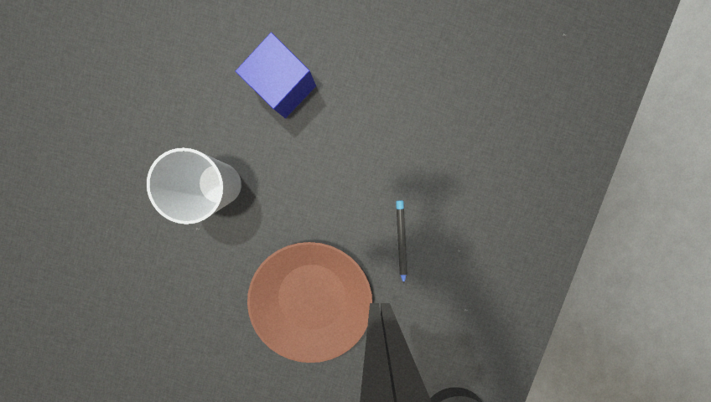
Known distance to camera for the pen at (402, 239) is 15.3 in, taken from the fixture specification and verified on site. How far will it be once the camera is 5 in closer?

10.3 in

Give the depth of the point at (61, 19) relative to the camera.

14.7 in

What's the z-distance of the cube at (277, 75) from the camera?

12.8 in

